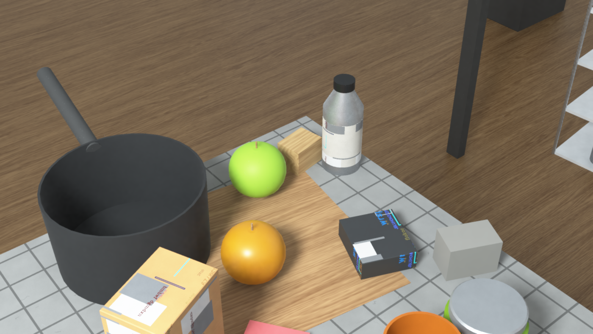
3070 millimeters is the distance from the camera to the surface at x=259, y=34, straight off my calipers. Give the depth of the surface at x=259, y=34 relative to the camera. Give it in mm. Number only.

3070

